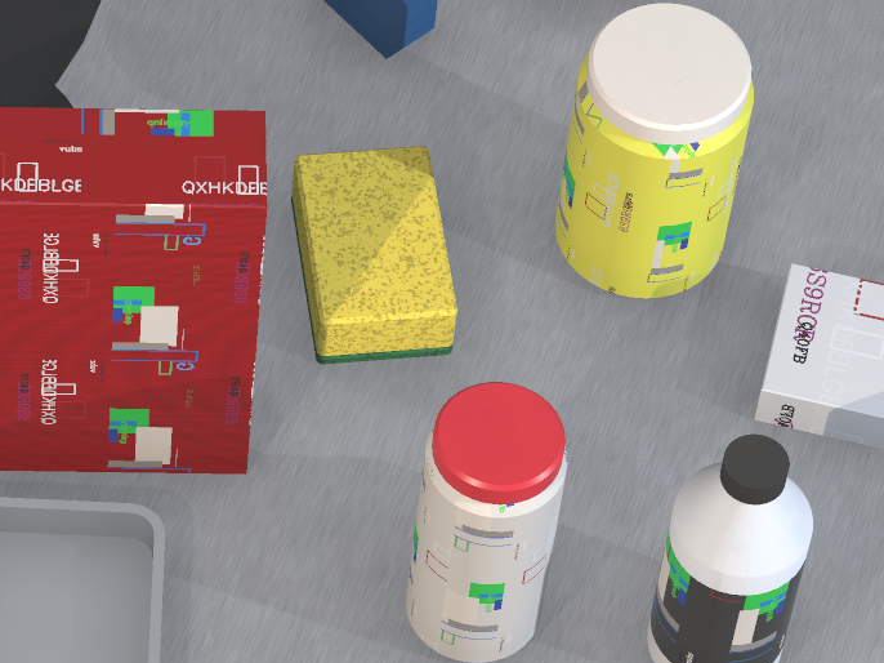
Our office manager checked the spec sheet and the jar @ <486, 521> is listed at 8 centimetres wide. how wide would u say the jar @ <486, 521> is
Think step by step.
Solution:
Real size ≈ 8.0 cm (your figure)
There's nothing to calculate: the width is 8.0 cm.
